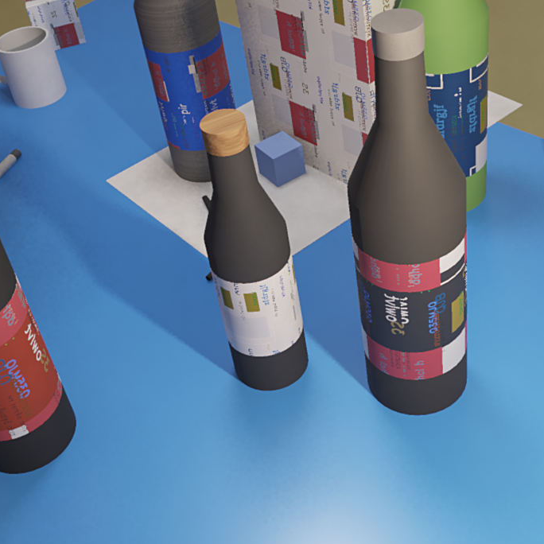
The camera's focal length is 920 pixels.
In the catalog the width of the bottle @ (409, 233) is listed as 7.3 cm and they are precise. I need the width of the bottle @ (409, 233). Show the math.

Real span = 7.3 cm (as stated)
Answer: 7.3 cm
